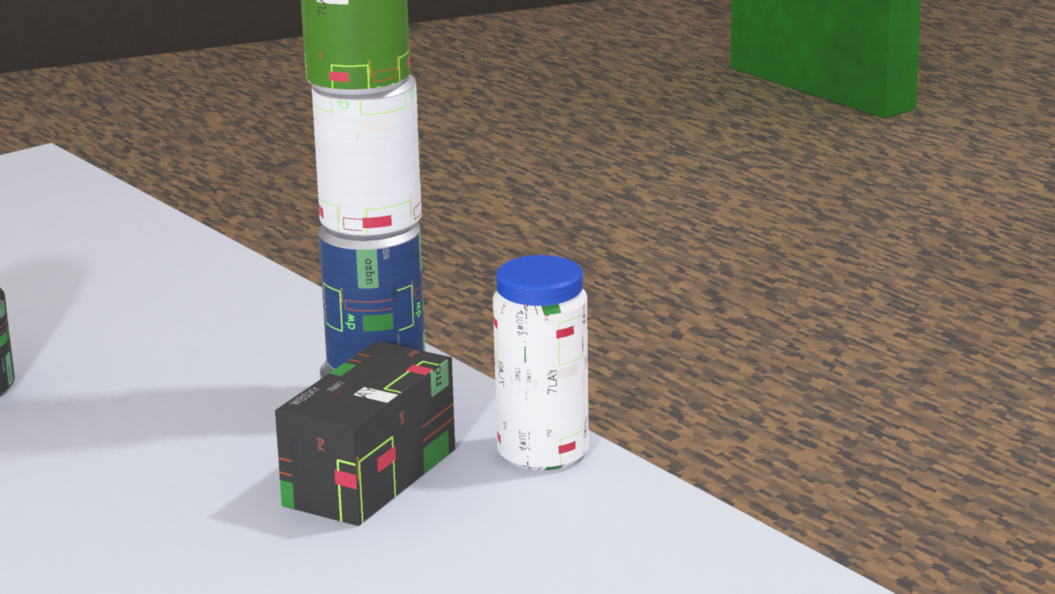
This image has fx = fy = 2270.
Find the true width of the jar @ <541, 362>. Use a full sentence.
The jar @ <541, 362> measures 0.06 m across.
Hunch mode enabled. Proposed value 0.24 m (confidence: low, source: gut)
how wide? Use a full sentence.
The width of the jar @ <541, 362> is 0.06 m.
